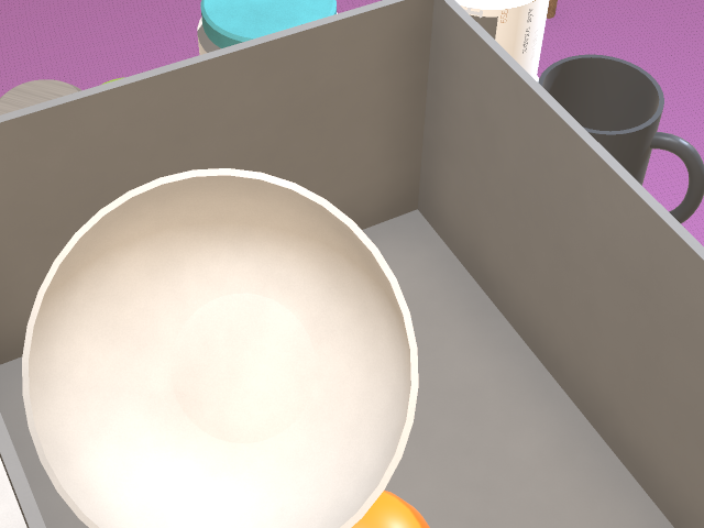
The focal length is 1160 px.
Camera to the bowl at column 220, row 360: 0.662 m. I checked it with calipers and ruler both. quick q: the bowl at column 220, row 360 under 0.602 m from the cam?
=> no
